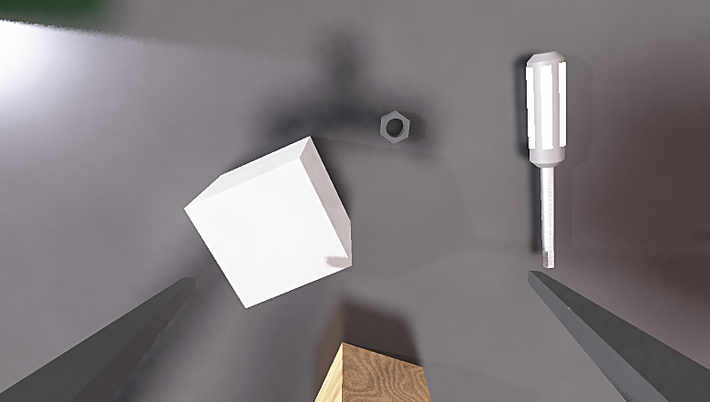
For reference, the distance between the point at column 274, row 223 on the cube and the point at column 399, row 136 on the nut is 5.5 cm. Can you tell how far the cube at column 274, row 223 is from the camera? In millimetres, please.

approximately 118 millimeters

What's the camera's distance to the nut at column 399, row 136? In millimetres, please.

approximately 143 millimeters

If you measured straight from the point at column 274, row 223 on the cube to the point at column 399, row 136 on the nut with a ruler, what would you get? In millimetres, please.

55 millimeters

